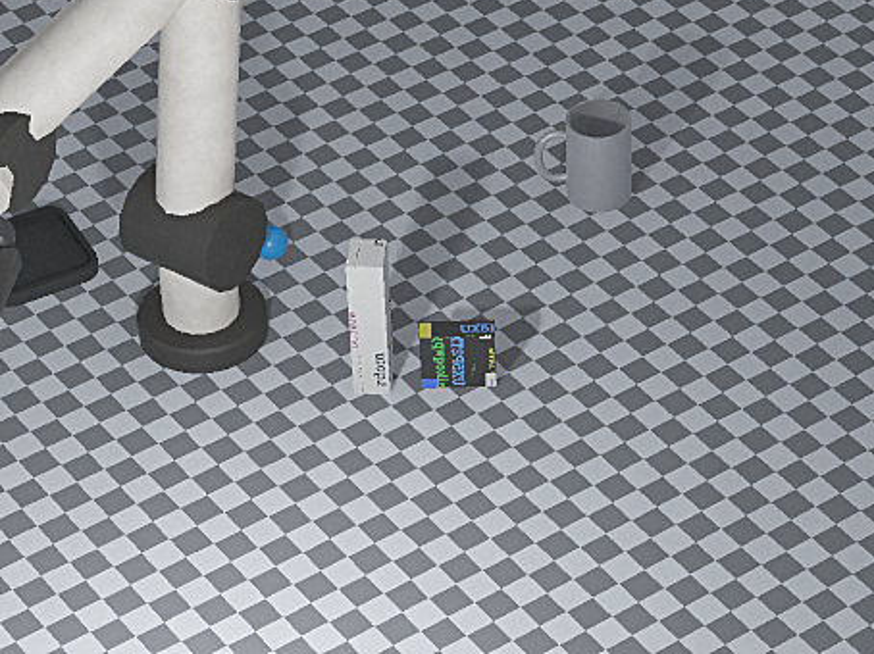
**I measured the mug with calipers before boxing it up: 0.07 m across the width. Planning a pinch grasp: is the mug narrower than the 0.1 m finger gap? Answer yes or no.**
yes

